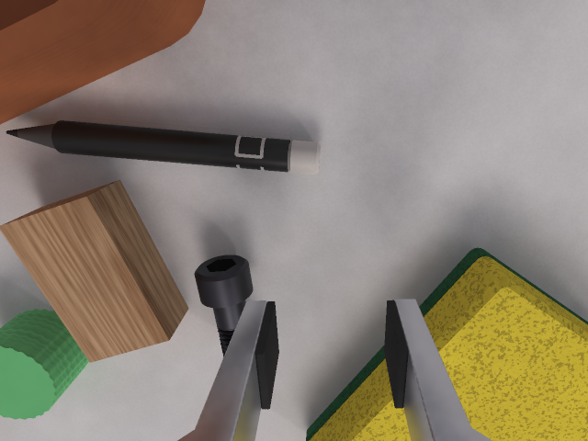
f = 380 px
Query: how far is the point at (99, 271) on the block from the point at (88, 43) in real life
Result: Close to 7 cm.
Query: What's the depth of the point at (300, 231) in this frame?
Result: I'd estimate 13.9 cm.
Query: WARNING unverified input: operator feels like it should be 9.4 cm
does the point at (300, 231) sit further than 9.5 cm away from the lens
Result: yes
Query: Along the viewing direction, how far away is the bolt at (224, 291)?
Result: 12.9 cm.
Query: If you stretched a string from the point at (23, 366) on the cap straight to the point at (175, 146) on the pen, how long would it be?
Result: Looks like 9.6 cm.
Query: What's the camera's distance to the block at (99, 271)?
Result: 12.9 cm.
